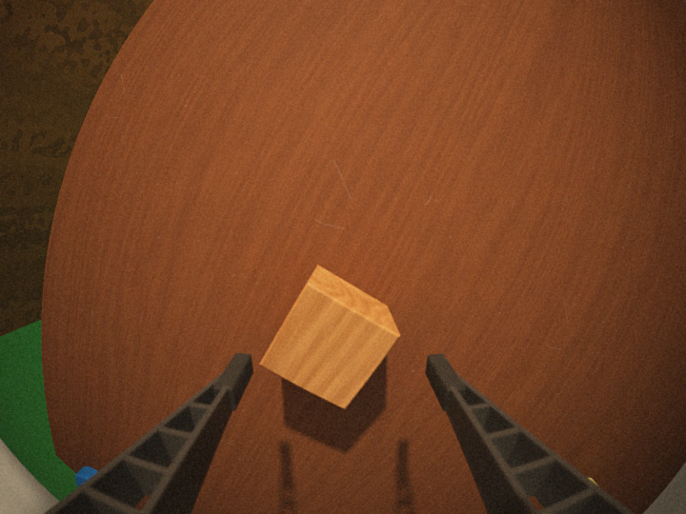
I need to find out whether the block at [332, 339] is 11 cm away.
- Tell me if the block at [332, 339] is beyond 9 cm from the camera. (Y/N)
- Y
